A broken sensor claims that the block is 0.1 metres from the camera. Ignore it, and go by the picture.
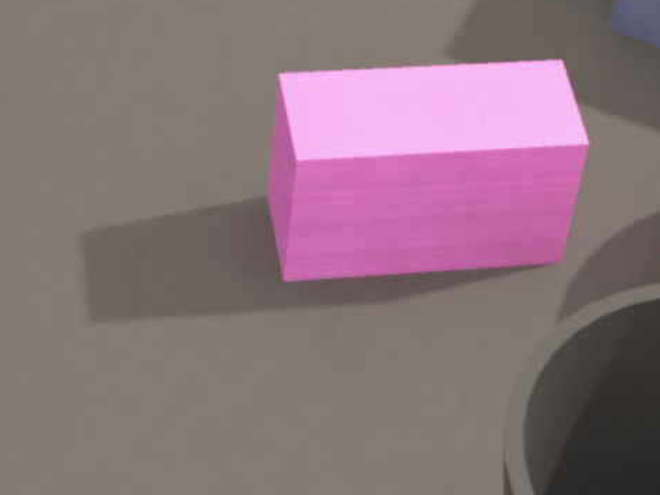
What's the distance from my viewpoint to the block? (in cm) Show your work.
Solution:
Physical size: about 4.3 cm
Opposite edges: (422, 67), (432, 271)
Size in pixels = sqrt((432 - 422)^2 + (271 - 67)^2) = 204 px
Focal length: about 2320 px
Distance from the camera = focal length * physical size / size in pixels = 2320 * 4.3 / 204 = 48.9 cm
